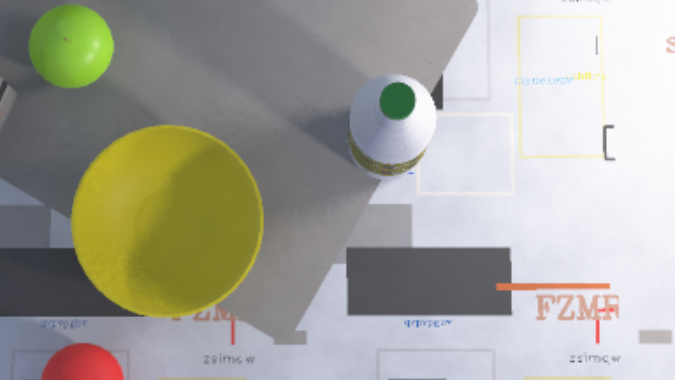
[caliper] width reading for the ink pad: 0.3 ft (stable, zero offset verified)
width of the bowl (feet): 0.6
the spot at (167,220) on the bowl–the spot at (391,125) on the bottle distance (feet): 1.1
